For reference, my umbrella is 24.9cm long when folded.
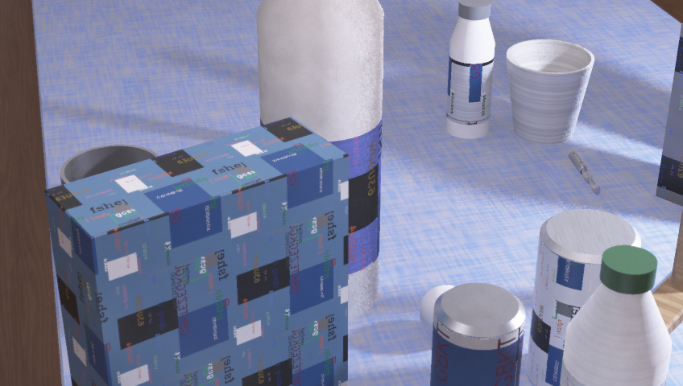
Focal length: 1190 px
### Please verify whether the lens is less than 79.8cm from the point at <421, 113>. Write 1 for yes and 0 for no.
0

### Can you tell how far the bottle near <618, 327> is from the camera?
65.5cm.

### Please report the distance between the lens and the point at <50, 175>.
110.1cm.

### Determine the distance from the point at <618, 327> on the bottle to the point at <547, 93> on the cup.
49.5cm.

